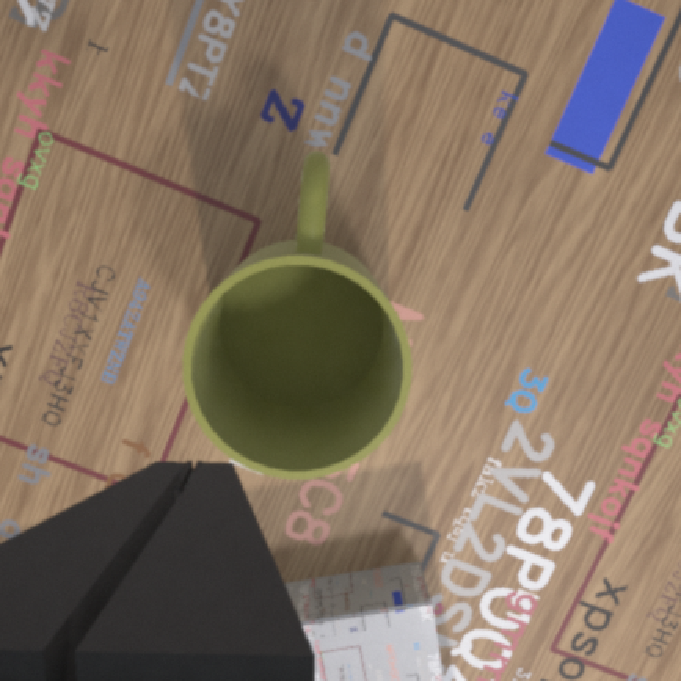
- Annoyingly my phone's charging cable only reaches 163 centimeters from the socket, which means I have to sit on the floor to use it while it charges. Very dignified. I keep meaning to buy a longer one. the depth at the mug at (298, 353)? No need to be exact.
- 33 centimeters
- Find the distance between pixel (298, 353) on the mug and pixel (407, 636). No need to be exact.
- 13 centimeters
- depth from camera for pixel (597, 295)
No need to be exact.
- 34 centimeters
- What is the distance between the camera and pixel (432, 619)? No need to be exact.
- 33 centimeters
